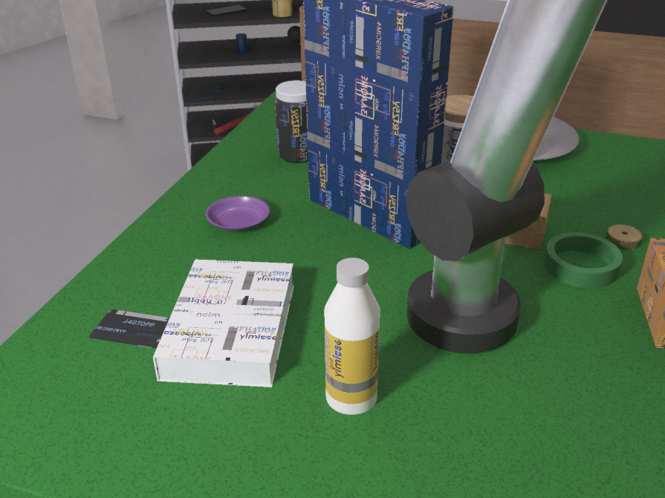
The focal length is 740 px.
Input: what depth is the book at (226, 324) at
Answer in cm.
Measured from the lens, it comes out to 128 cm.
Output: 128
